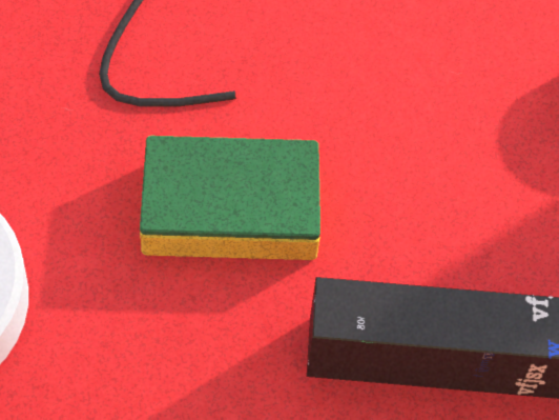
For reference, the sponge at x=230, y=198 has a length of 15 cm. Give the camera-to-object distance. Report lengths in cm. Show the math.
Physical size = 15.0 cm (from the question)
Edge pixels: (141, 195), (319, 200)
Apparent size = √((319 - 141)² + (200 - 195)²) = 178 px
Focal length ≈ 1320 px
Depth = focal length · physical size / apparent size = 1320 · 15.0 / 178 = 111.2 cm
